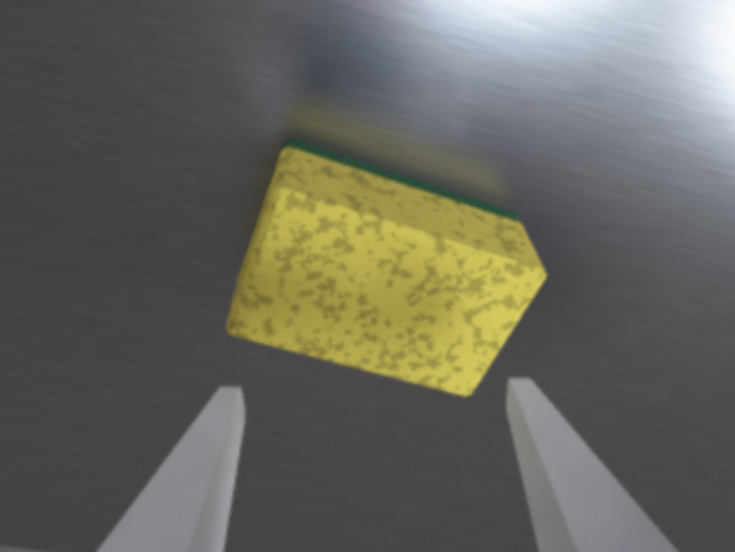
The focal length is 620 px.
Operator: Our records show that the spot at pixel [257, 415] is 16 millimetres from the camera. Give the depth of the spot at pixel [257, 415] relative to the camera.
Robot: I think there's been a mix-up: it looks like 274 millimetres, not 16 millimetres.
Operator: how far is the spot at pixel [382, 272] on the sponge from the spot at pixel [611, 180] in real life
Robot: 90 millimetres.
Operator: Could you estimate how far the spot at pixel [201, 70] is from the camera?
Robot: 184 millimetres.
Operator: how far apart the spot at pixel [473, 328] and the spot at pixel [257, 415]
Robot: 118 millimetres.
